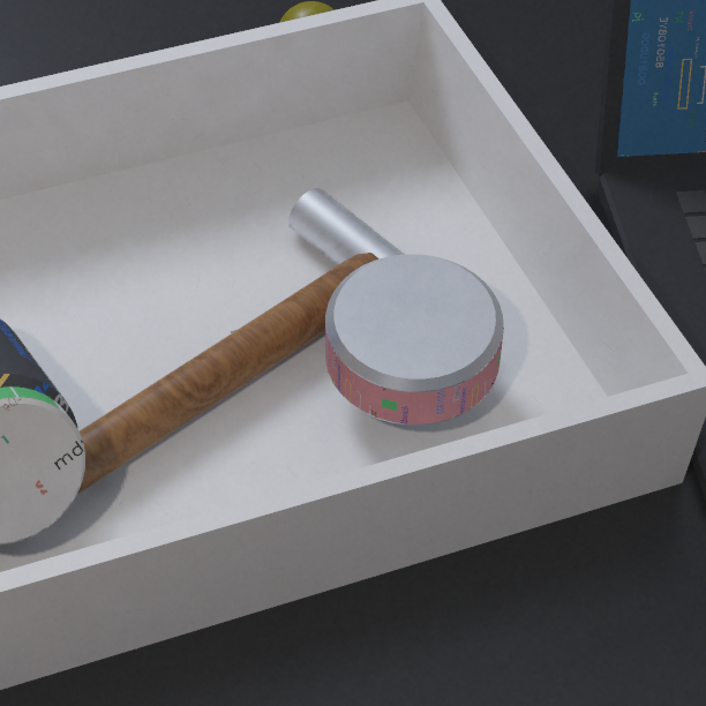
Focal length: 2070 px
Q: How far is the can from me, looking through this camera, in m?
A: around 0.983 m
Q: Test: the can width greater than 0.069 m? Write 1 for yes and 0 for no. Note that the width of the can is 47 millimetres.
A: 0
